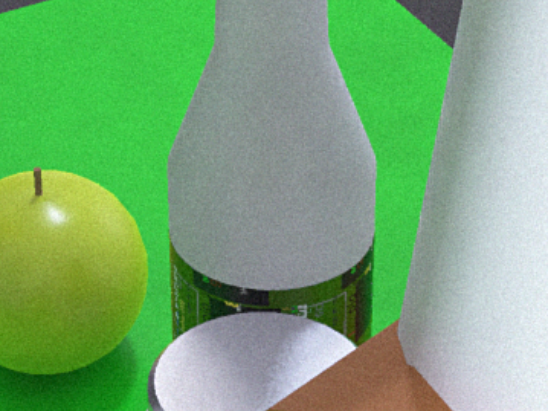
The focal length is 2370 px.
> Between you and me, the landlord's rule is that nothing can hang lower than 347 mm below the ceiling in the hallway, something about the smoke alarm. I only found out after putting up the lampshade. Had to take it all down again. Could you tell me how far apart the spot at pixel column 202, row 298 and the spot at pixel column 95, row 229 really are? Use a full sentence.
Between the spot at pixel column 202, row 298 and the spot at pixel column 95, row 229, the distance is 114 mm.
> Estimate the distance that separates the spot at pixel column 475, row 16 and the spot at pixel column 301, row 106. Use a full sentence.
The straight-line distance between the spot at pixel column 475, row 16 and the spot at pixel column 301, row 106 is 215 mm.
